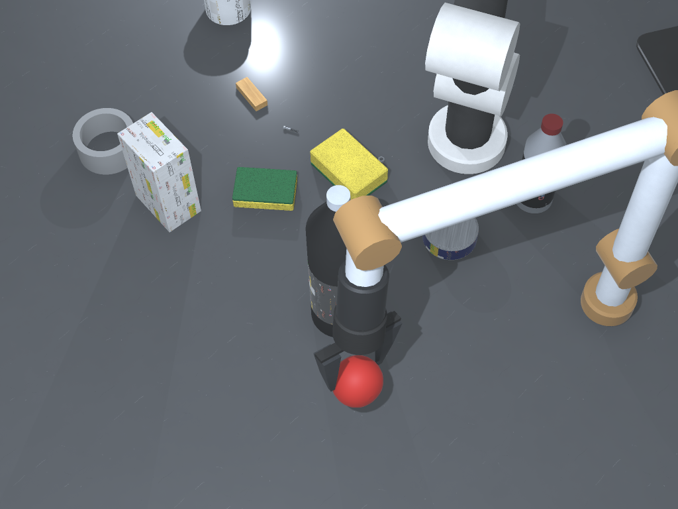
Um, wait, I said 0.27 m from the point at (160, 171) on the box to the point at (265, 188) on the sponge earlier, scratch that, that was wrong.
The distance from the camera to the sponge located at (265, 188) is 1.7 m.
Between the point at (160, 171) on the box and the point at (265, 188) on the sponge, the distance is 0.2 m.
